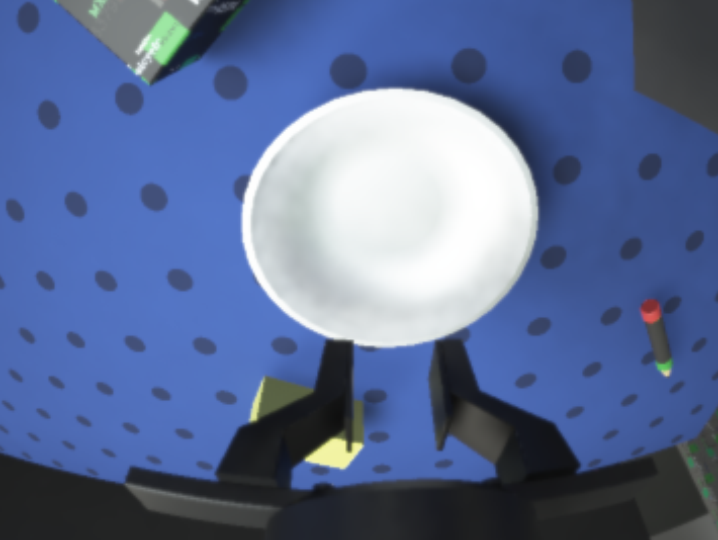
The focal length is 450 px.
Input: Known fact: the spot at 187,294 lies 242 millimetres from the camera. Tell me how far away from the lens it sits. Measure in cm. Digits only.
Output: 24.2
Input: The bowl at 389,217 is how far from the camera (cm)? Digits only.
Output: 20.8
